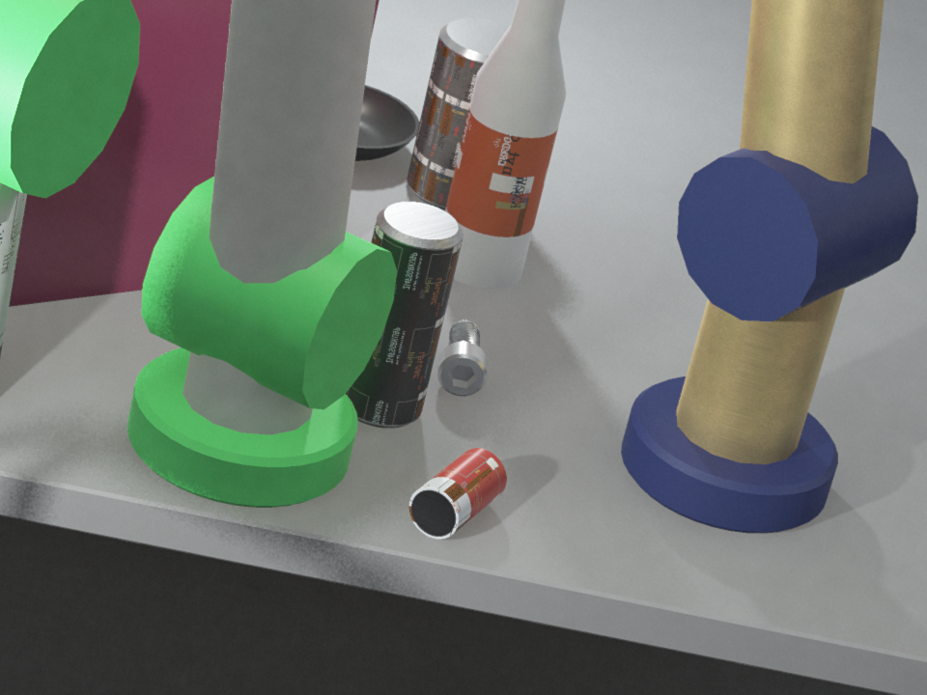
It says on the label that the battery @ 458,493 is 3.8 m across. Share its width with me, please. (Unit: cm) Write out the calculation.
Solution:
3.8 m can't be right, so I'll go by the picture.
Distance from the camera: about 194.5 cm
Endpoints: (440, 471), (475, 515)
Size in pixels = sqrt((475 - 440)^2 + (515 - 471)^2) = 56 px
Focal length: about 3330 px
True size = distance from the camera * size in pixels / focal length = 194.5 * 56 / 3330 = 3.3 cm
